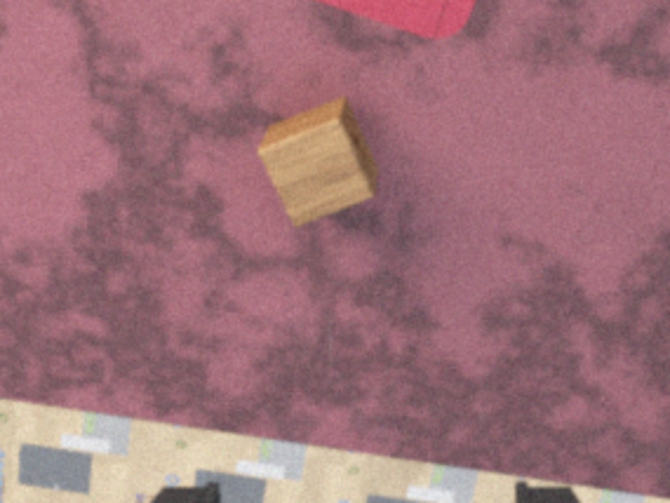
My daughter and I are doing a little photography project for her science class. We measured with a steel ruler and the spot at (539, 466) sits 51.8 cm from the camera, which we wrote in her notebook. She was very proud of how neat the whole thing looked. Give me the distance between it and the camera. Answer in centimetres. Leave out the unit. 51.8
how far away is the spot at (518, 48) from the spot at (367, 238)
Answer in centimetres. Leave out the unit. 10.9
